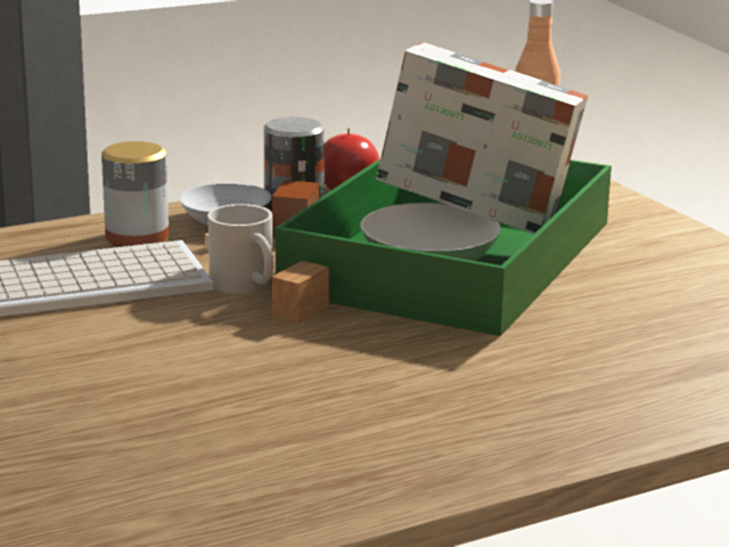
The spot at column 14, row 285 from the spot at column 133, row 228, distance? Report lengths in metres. about 0.19 m
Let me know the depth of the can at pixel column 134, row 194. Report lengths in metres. about 1.82 m
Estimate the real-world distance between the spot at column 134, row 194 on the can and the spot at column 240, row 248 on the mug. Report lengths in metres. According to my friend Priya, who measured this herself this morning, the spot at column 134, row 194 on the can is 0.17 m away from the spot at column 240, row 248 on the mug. 0.17 m
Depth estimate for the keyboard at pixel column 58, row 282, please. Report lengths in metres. about 1.6 m
